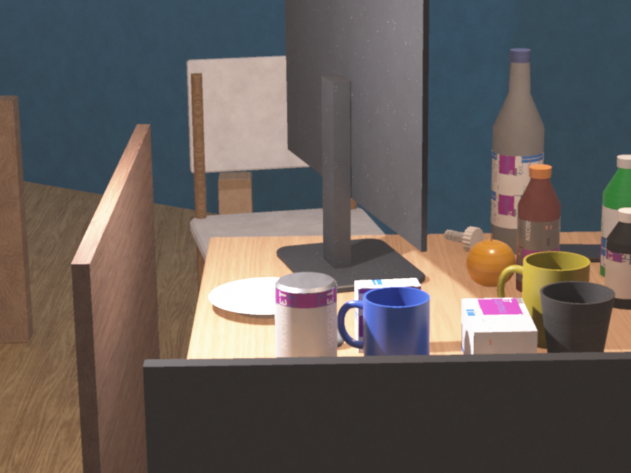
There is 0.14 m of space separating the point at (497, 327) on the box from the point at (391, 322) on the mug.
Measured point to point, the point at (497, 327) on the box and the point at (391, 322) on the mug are 0.14 m apart.
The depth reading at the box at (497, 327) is 2.05 m.
